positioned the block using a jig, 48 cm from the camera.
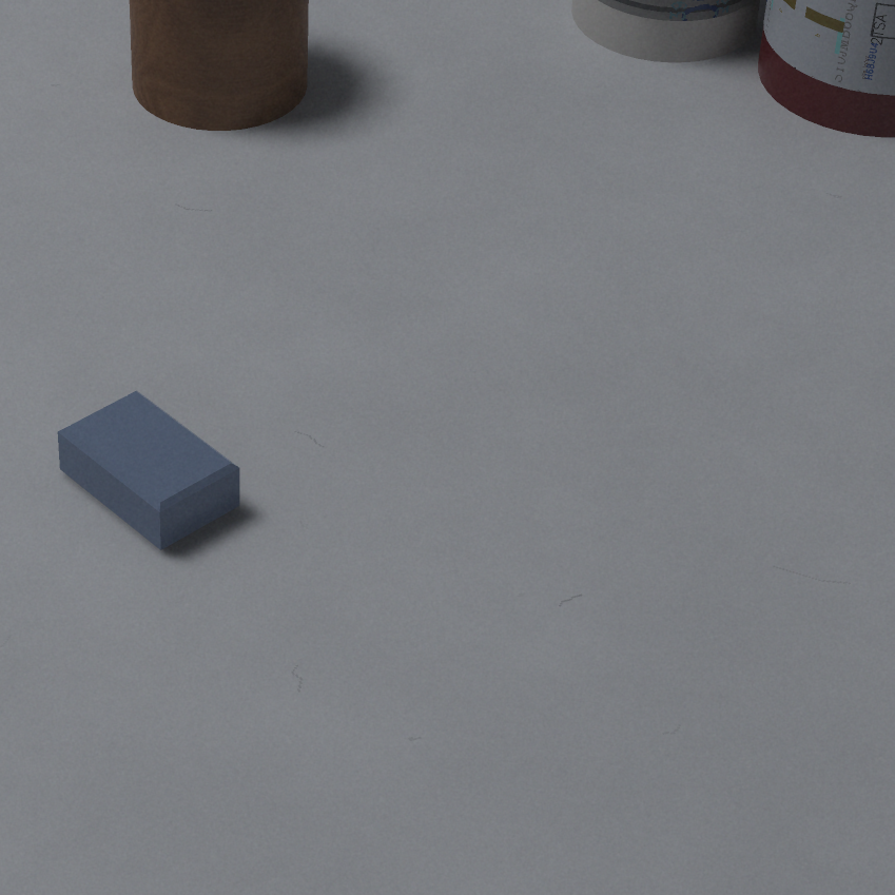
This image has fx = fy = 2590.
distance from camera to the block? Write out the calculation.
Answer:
Depth = 48.0 cm, as given
Answer: 48.0 cm
